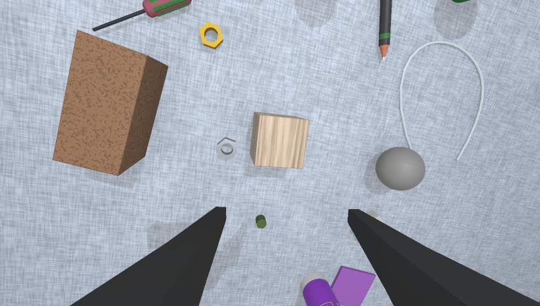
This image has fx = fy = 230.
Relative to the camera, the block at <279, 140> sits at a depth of 284 mm.
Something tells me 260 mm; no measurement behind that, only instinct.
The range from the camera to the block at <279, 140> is 284 mm.
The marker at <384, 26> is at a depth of 323 mm.
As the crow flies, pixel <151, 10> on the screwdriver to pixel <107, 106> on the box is 128 mm.
